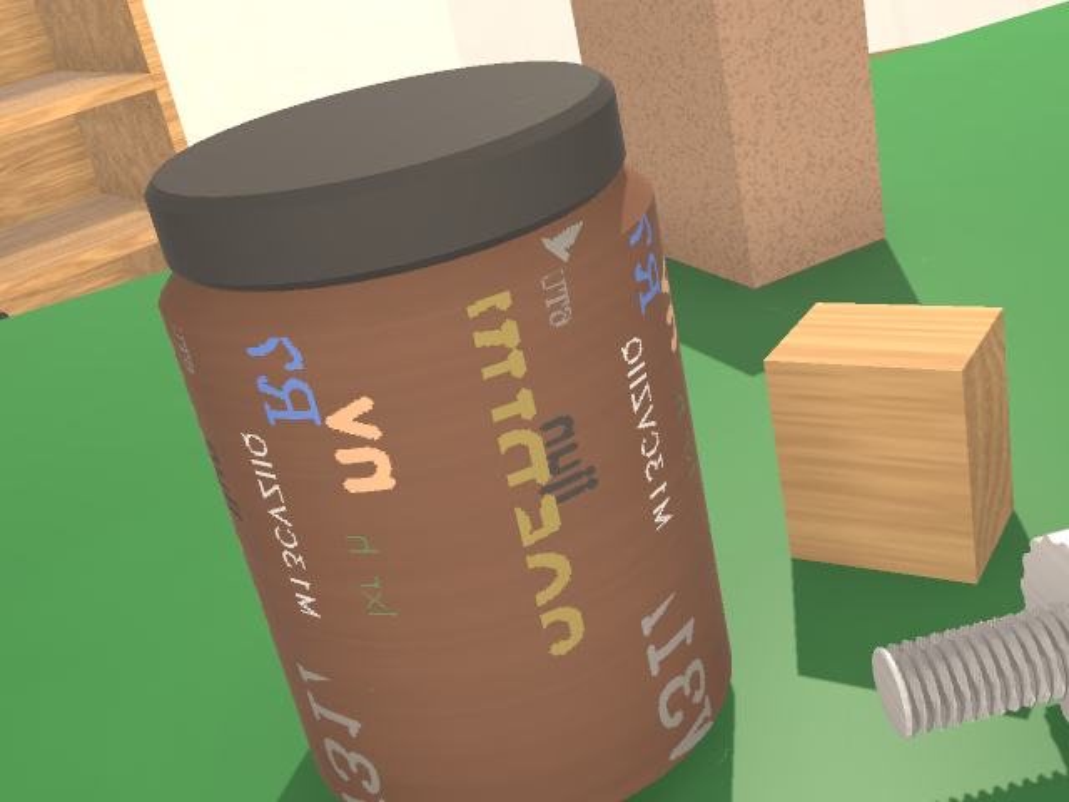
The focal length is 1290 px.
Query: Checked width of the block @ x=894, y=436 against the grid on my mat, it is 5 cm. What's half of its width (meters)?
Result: 0.025m
